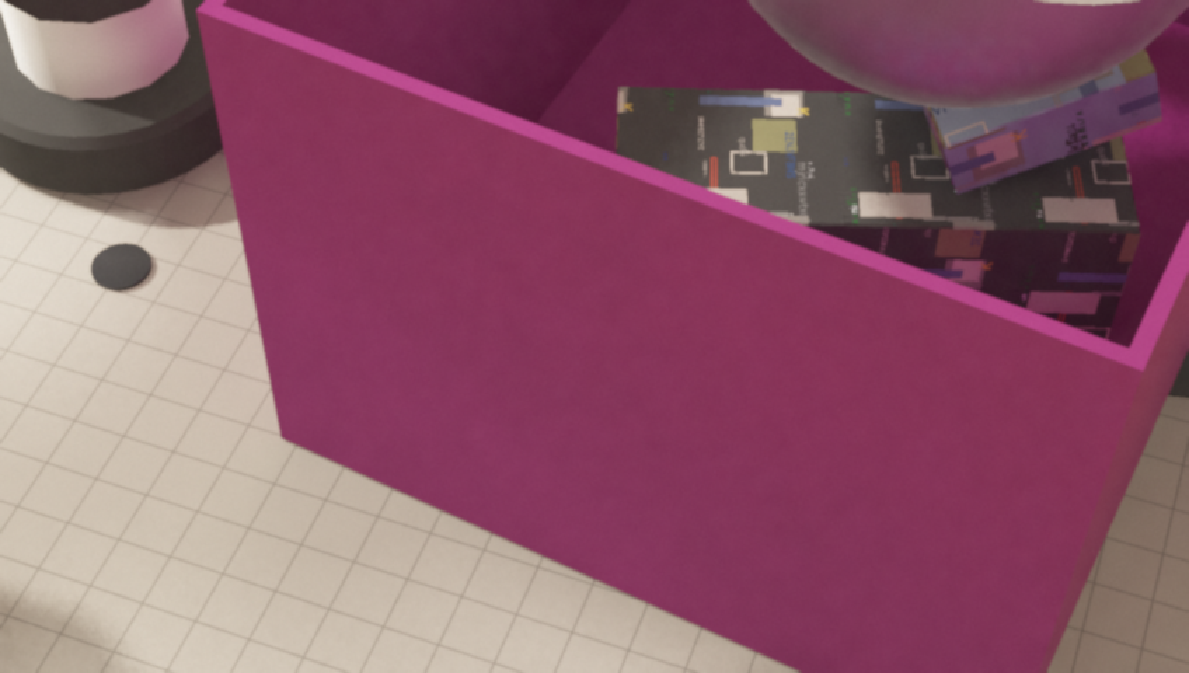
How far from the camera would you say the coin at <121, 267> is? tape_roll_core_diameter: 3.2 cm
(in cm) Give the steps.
Real span: about 2.5 cm
Edge pixels: (91, 266), (150, 266)
Span in the image = 150 - 91 = 59 px
Focal length: about 2000 px
Depth = focal length * real span / span in the image = 2000 * 2.5 / 59 = 84.7 cm
